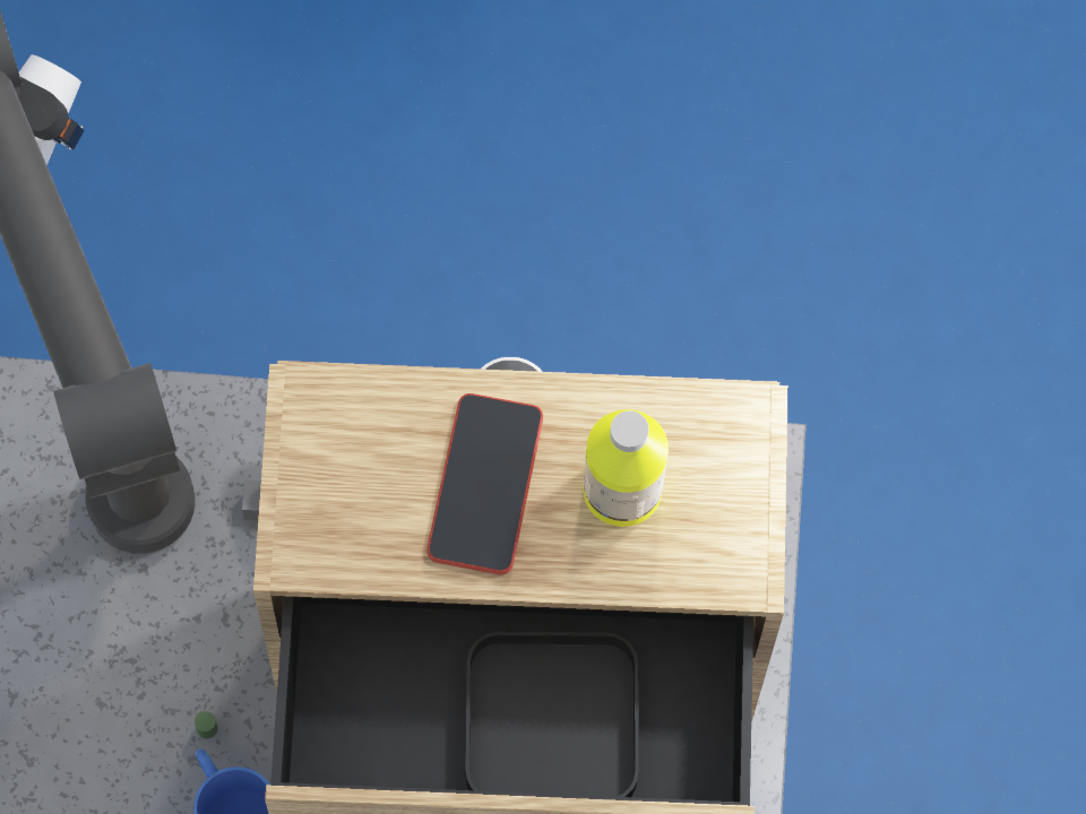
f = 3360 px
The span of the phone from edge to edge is 0.07 metres.
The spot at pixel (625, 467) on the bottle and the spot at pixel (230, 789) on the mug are 0.77 metres apart.
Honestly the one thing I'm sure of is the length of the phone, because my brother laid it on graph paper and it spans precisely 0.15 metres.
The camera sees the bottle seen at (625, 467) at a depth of 2.7 metres.
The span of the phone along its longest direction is 0.15 metres.
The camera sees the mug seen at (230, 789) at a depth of 3.31 metres.
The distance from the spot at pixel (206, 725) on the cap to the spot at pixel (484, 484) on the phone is 0.63 metres.
